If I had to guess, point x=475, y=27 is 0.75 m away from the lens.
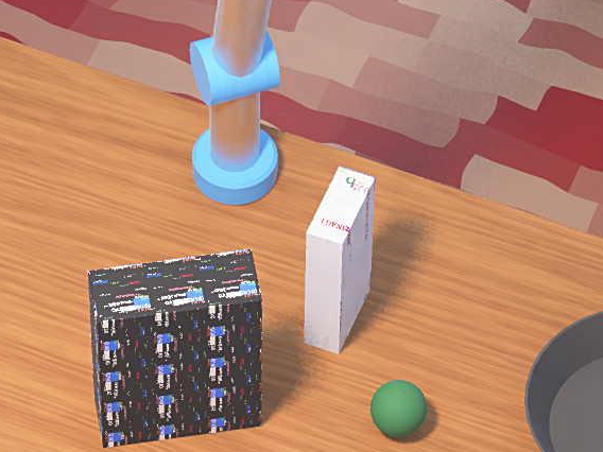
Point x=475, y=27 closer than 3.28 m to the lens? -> No
